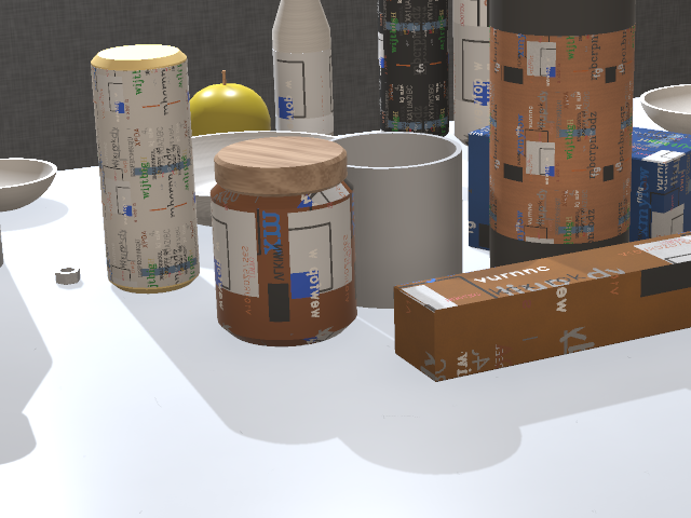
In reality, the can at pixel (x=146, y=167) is 0.052 metres wide.
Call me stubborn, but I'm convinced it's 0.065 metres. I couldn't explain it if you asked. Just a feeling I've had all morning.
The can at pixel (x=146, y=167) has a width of 0.052 metres.
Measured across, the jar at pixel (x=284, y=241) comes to 0.073 metres.
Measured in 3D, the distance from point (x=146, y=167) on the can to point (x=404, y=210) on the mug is 0.145 metres.
